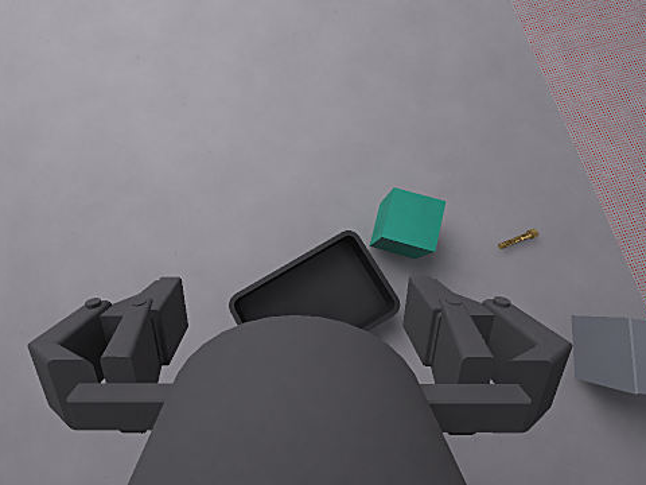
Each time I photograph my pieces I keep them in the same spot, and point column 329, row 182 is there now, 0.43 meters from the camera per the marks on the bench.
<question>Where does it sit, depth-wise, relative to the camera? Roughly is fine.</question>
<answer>0.43 meters</answer>
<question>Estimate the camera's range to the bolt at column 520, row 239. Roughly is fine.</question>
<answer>0.43 meters</answer>
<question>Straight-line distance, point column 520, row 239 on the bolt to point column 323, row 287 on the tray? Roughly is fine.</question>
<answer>0.24 meters</answer>
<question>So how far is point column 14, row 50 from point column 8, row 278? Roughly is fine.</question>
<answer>0.32 meters</answer>
